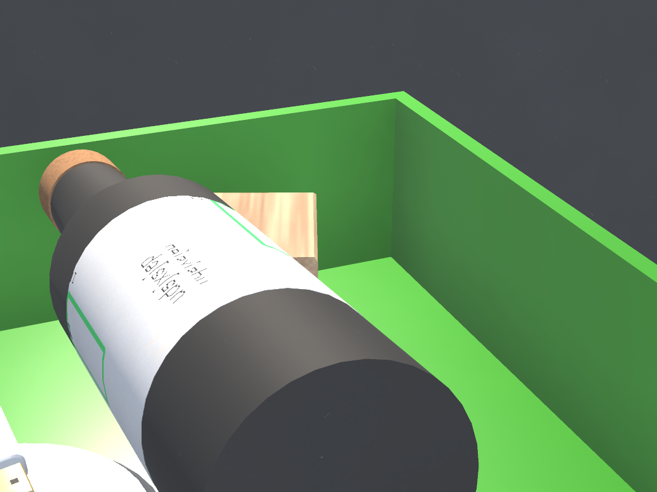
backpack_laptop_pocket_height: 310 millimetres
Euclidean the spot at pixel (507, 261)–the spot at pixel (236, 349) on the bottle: 206 millimetres.
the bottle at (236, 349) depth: 243 millimetres.
